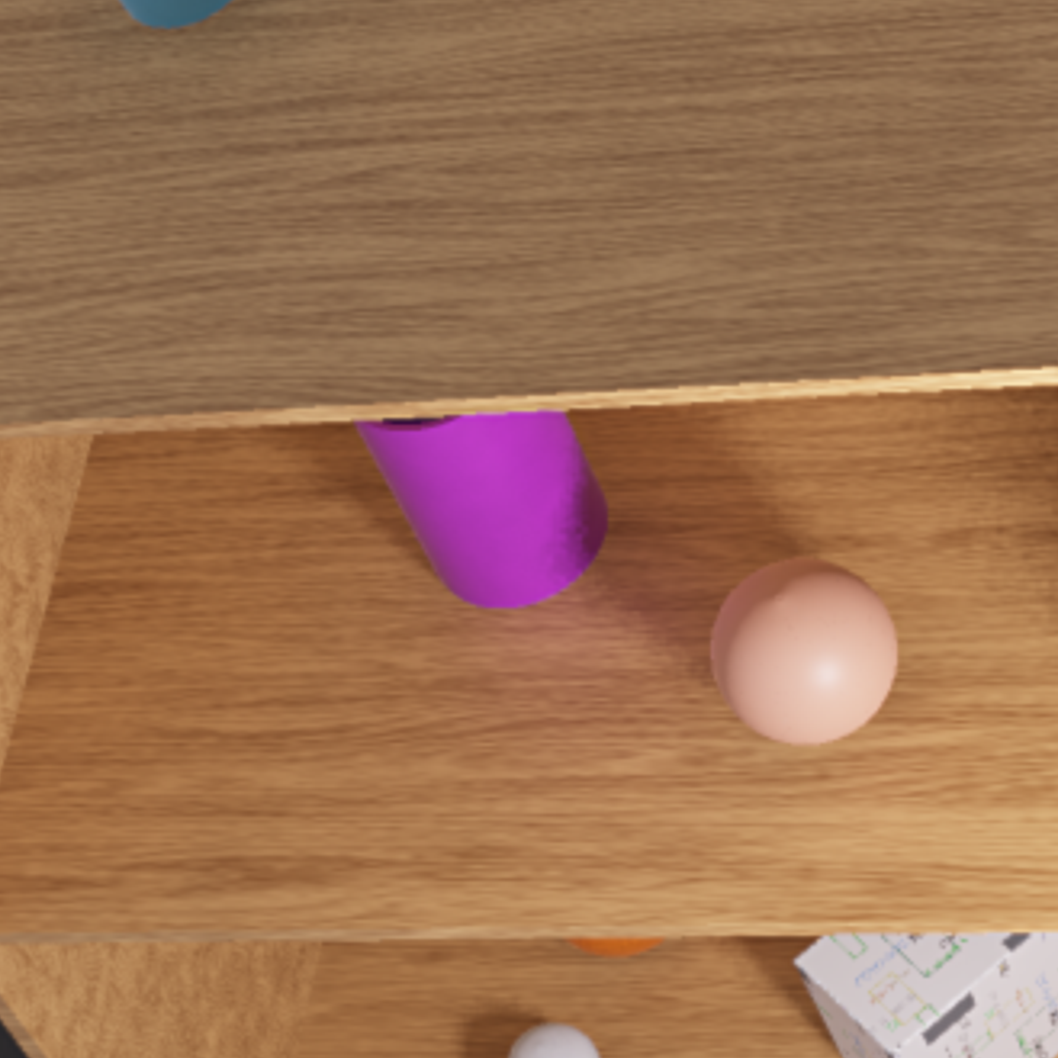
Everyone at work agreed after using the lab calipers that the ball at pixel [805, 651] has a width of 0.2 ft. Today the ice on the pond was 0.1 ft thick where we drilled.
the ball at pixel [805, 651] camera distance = 5.2 ft
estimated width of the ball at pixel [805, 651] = 0.2 ft
